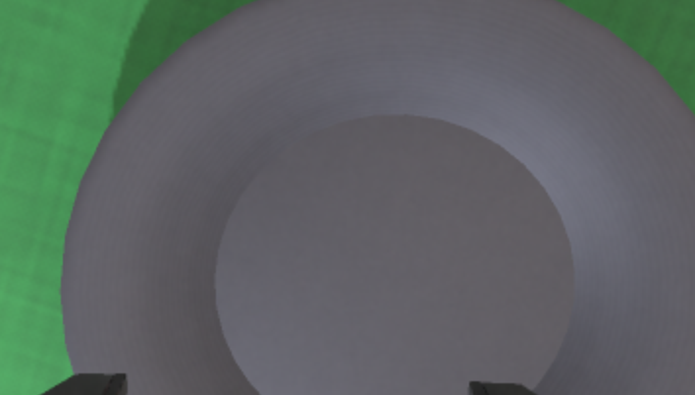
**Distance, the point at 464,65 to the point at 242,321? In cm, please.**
9cm

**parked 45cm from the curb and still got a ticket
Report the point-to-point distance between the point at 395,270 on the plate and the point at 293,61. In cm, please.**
6cm

